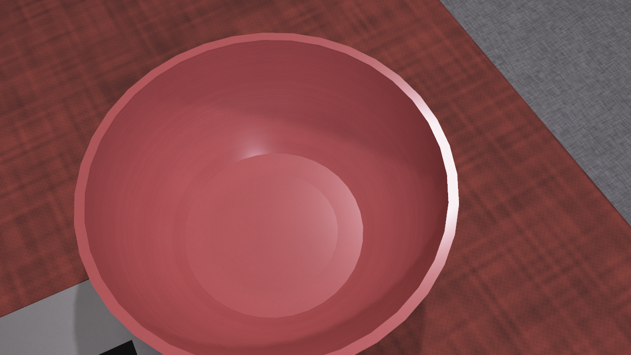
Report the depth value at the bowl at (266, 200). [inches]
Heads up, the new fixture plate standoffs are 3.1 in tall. Approximately 9.8 in.
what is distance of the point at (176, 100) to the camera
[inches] Approximately 9.5 in.
